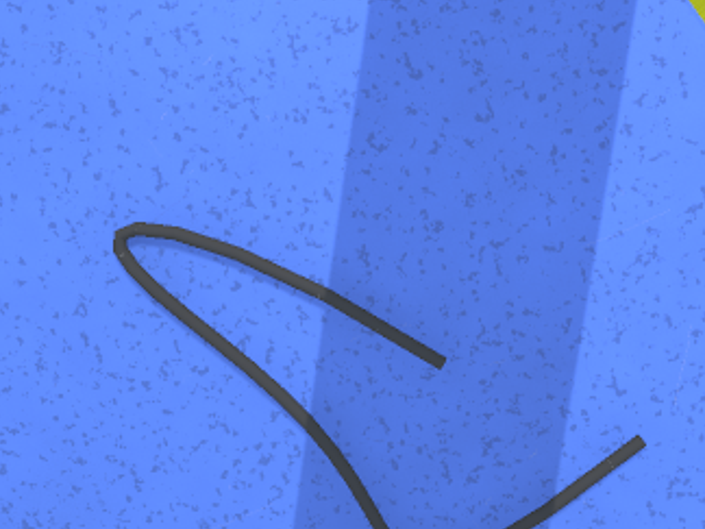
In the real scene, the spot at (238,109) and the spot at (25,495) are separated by 6.6 inches, point to point.
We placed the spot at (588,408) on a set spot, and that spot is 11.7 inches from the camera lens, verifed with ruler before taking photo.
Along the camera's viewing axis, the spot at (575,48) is 10.6 inches out.
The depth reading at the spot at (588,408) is 11.7 inches.
